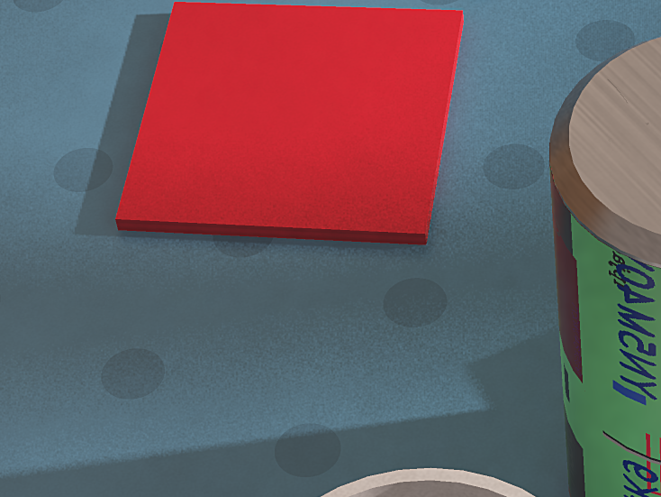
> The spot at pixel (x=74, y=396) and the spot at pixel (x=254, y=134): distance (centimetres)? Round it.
9
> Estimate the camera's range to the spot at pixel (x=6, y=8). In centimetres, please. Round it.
75
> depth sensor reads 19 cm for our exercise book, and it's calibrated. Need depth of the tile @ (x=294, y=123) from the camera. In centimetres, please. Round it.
70
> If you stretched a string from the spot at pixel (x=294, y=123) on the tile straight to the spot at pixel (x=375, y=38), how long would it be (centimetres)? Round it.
4
